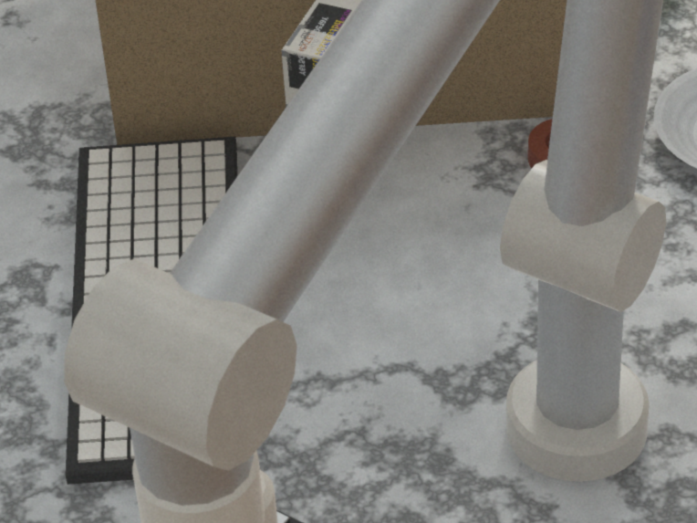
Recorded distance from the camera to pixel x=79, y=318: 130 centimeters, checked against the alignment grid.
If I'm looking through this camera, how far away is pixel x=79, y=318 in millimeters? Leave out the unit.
1300
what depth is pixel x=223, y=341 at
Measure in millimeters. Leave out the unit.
1270
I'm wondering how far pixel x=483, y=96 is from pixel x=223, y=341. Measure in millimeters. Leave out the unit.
1024
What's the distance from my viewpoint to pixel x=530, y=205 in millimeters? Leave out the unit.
1791
